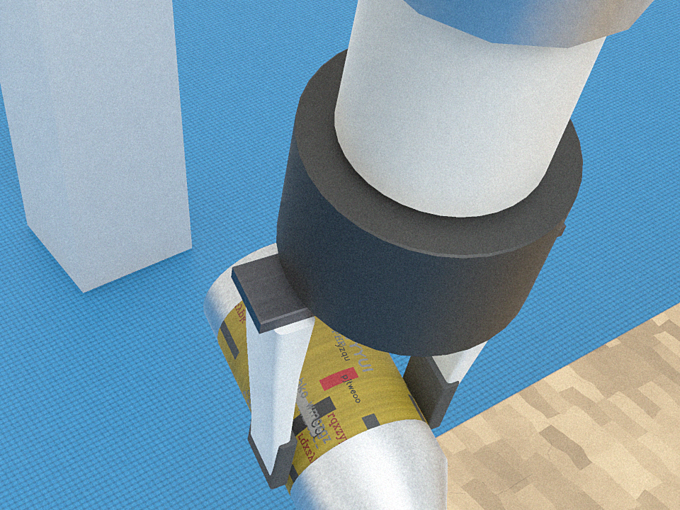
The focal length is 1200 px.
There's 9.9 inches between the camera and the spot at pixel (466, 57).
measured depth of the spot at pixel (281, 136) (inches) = 94.4
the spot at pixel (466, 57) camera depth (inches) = 9.9
